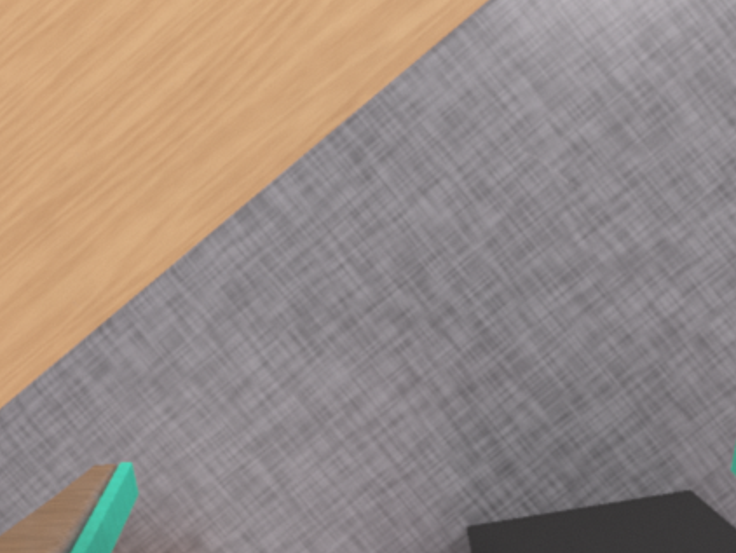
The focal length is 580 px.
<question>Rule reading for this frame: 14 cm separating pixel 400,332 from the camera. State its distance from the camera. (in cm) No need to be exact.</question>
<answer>14 cm</answer>
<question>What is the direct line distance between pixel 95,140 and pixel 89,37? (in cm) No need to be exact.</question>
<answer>13 cm</answer>
